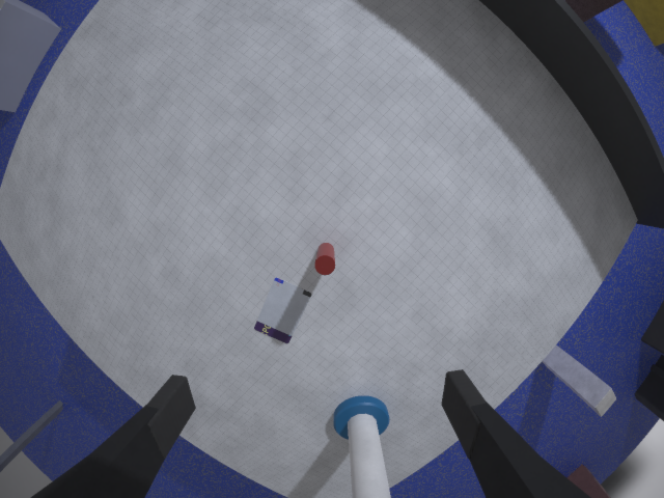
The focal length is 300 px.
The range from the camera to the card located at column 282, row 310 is 406 millimetres.
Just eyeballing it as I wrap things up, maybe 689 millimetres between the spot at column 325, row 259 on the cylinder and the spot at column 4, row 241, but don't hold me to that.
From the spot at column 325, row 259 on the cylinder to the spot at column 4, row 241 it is 711 millimetres.
